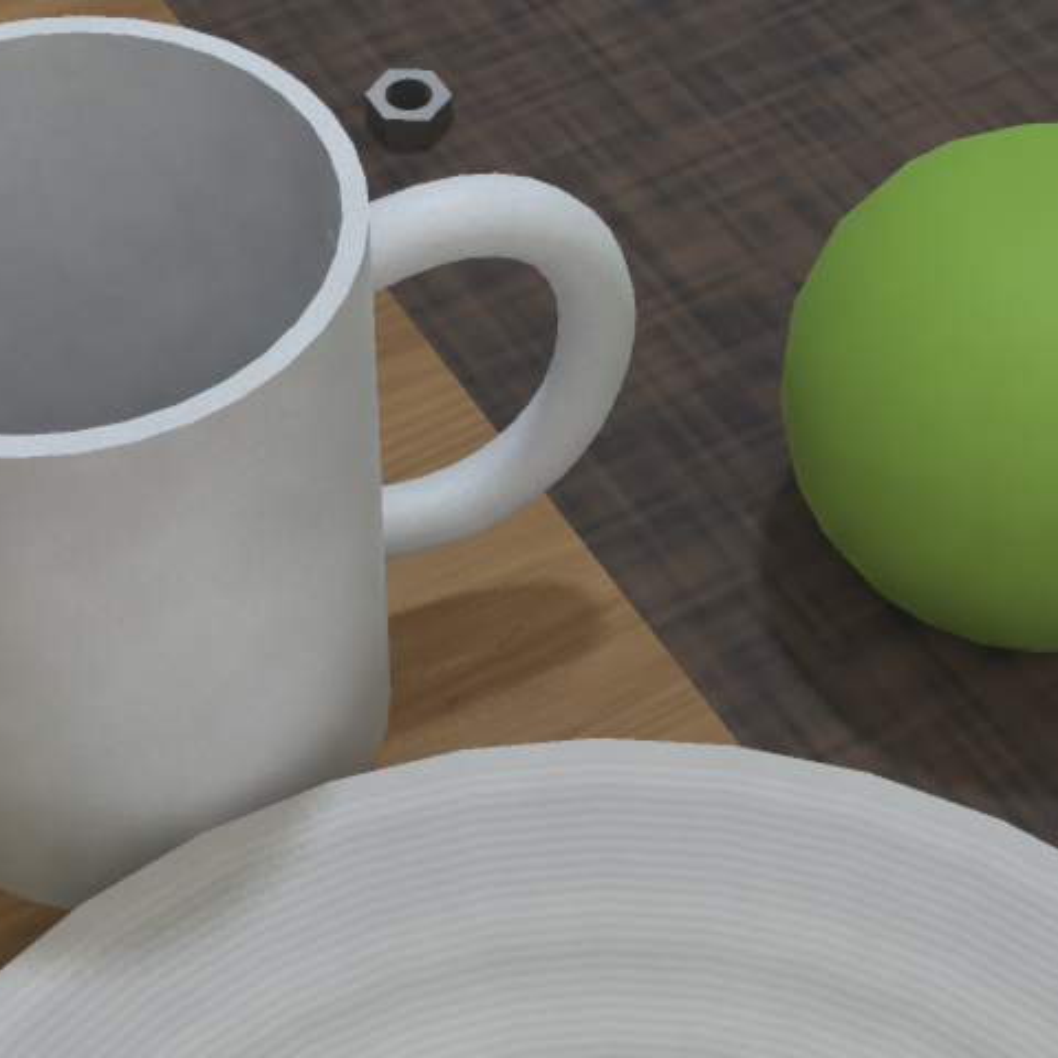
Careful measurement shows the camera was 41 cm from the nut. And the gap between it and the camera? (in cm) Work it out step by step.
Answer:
Distance = 41.0 cm (from the question)
No estimate is needed, so the answer is 41.0 cm.
